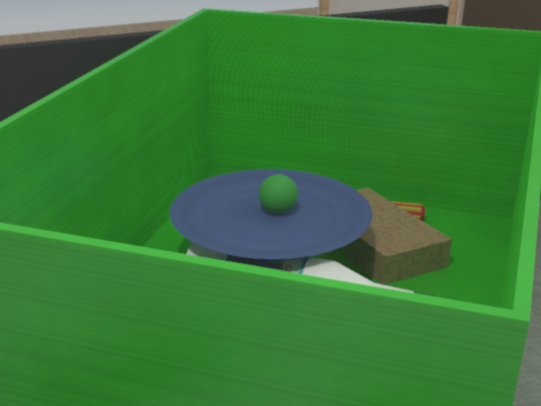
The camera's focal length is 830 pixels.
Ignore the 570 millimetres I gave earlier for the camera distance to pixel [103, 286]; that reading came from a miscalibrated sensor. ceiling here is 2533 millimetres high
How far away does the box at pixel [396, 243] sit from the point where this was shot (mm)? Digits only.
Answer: 868
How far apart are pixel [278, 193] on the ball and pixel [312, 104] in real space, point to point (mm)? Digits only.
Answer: 227
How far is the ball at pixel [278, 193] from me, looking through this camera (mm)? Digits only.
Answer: 831
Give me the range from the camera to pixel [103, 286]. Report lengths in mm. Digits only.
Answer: 469
